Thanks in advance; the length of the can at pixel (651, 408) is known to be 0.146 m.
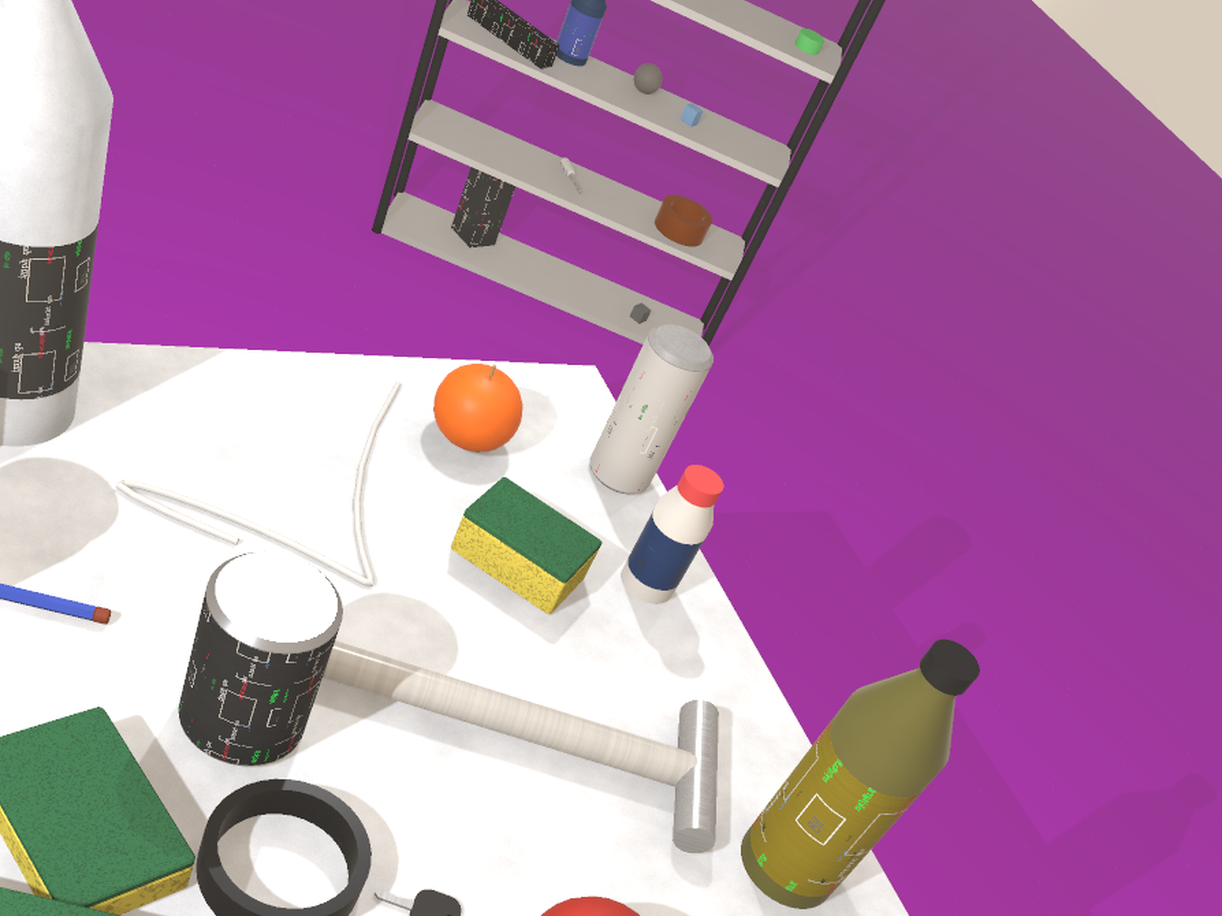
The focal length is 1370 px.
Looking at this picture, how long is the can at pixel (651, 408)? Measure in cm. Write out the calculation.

True span = 14.6 cm, as given
So the length is 14.6 cm.
